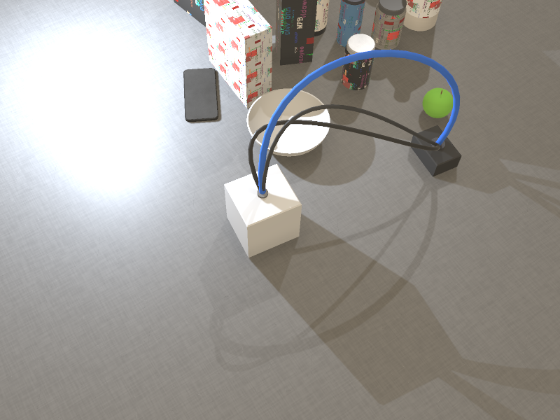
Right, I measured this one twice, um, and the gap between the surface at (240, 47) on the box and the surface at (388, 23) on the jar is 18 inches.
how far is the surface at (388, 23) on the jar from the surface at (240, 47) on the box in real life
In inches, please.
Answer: 18 inches
